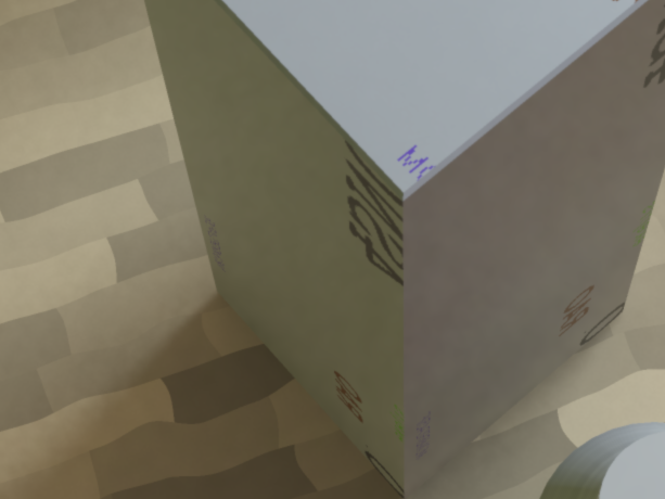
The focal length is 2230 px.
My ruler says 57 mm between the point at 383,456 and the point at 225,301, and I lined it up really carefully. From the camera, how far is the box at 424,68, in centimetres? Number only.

31.3

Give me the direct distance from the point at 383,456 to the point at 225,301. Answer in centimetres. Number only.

5.7

